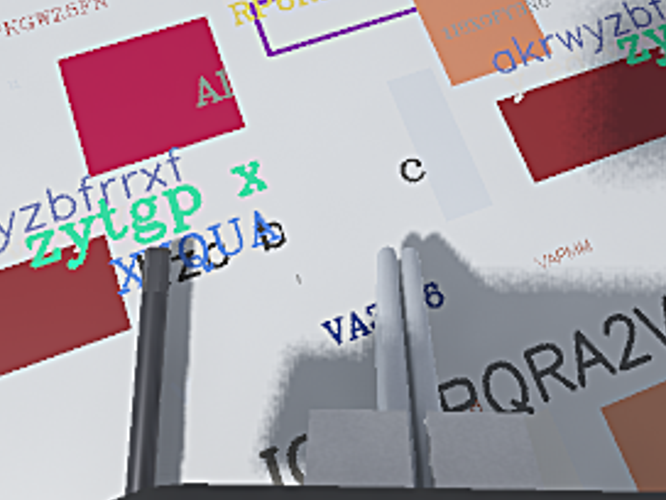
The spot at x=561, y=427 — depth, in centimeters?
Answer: 16 centimetres
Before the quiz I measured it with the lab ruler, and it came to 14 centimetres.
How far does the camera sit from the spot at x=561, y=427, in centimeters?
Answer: 14 centimetres
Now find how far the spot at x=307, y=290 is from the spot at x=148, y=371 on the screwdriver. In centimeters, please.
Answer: 3 centimetres
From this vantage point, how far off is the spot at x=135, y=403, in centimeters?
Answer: 13 centimetres
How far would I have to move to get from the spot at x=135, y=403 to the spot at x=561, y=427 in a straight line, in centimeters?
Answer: 8 centimetres
